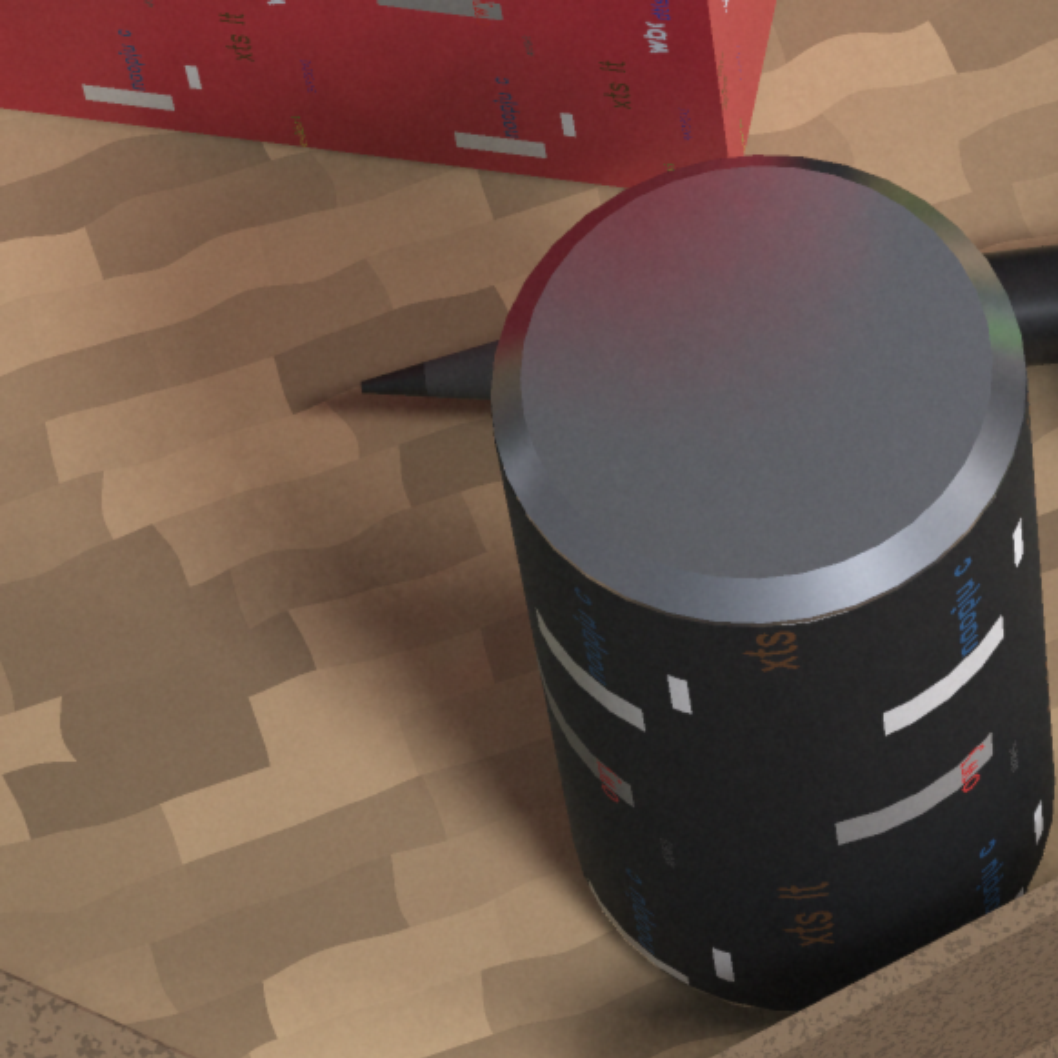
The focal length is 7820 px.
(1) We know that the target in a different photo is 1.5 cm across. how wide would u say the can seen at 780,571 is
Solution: My estimate is 6.5 cm.
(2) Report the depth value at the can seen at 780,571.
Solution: About 94.6 cm from the camera.
